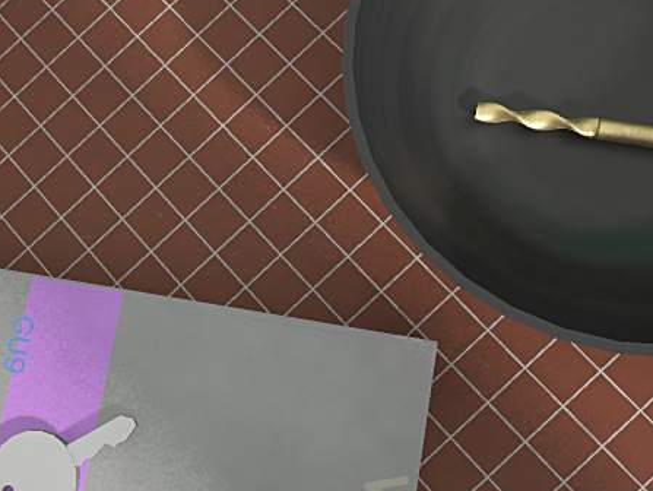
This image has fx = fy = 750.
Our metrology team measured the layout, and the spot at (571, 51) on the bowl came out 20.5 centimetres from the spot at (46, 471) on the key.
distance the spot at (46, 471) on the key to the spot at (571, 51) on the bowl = 20.5 centimetres
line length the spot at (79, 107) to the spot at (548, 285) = 16.5 centimetres
